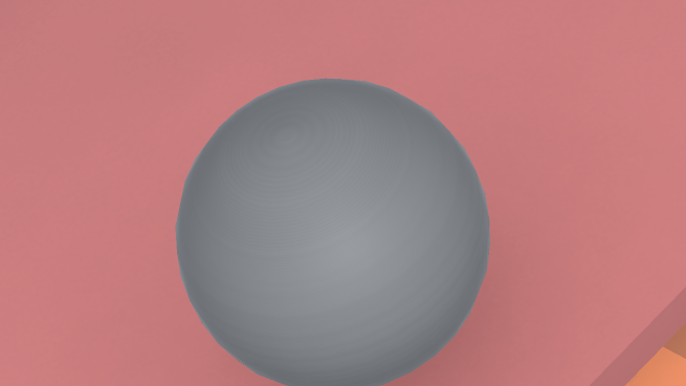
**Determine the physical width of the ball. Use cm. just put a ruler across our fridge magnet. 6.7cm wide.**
~4.3cm

